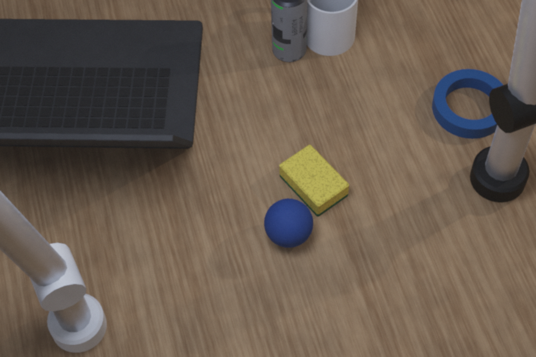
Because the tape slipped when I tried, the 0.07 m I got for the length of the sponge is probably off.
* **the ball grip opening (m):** 0.06
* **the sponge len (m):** 0.09
